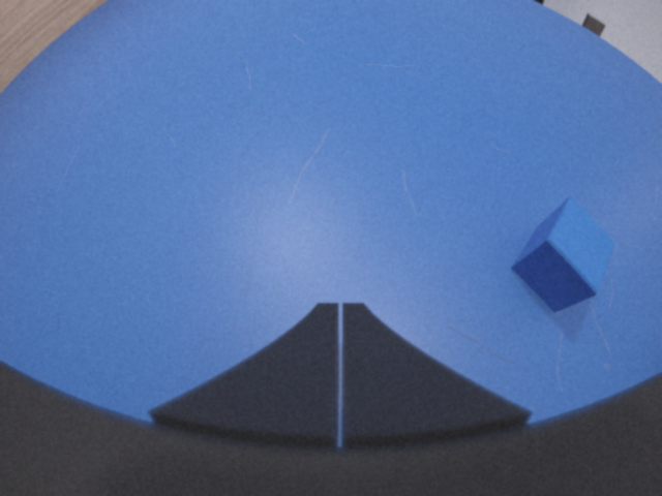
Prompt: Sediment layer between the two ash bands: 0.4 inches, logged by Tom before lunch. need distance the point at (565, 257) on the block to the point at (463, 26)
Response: Close to 8.8 inches.

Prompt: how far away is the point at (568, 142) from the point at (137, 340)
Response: The distance is about 9.5 inches.

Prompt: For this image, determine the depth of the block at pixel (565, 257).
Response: The depth is 3 inches.

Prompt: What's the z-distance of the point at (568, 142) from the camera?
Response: The depth is 5.3 inches.

